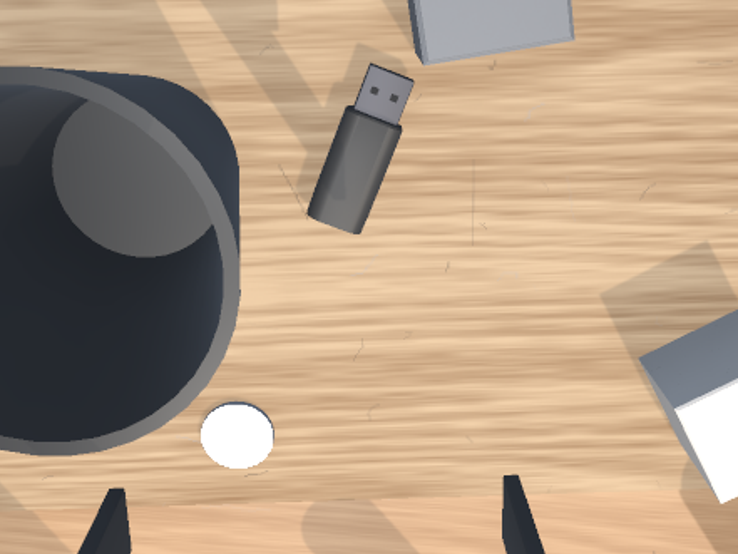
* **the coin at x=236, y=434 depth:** 0.26 meters
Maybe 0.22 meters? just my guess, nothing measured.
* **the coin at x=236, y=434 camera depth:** 0.26 meters
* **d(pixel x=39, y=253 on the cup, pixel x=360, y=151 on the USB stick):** 0.08 meters
